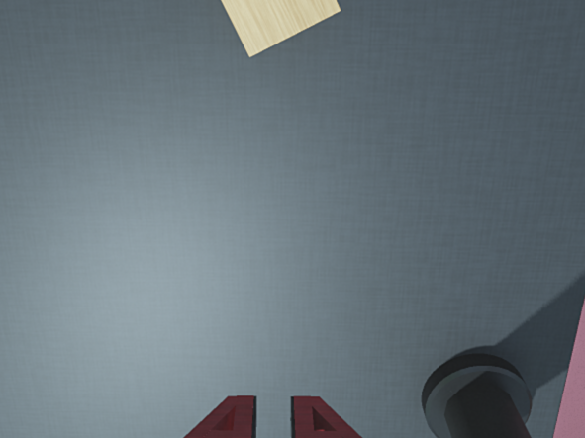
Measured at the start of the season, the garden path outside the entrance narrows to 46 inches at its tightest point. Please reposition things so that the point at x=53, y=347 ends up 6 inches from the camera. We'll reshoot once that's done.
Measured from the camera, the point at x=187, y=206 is 18.2 inches away.
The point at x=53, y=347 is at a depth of 20.2 inches.
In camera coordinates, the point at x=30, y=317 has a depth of 19.8 inches.
